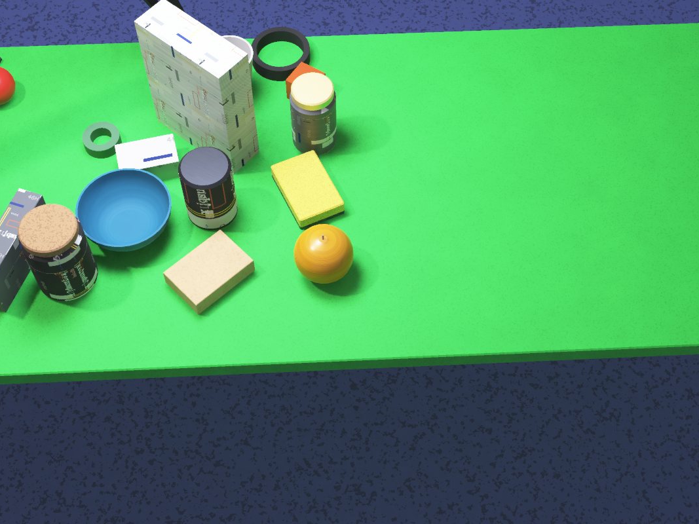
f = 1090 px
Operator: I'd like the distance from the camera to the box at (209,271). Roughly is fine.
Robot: 1.5 m
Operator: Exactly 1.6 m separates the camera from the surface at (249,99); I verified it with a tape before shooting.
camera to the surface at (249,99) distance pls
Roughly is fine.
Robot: 1.6 m
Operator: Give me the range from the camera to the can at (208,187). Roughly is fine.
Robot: 1.5 m
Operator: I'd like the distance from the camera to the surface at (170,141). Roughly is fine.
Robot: 1.7 m
